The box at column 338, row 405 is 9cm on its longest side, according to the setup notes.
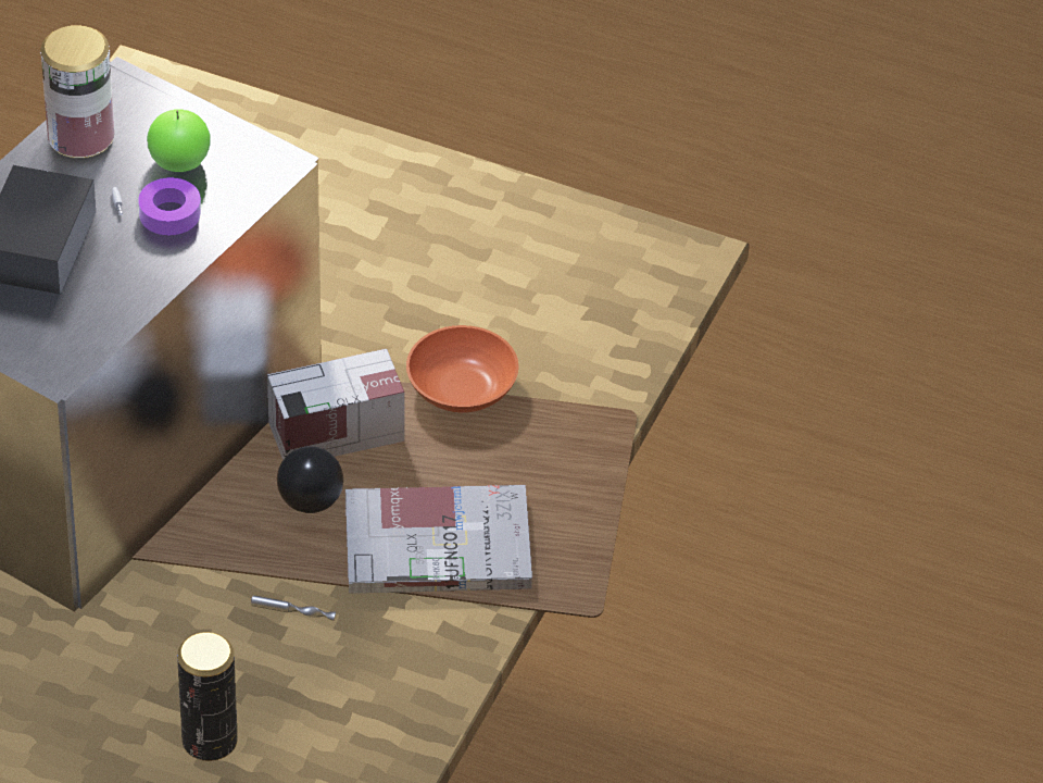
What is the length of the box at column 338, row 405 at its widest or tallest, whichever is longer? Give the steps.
True size ≈ 9.0 cm (your figure)
So the length is 9.0 cm.
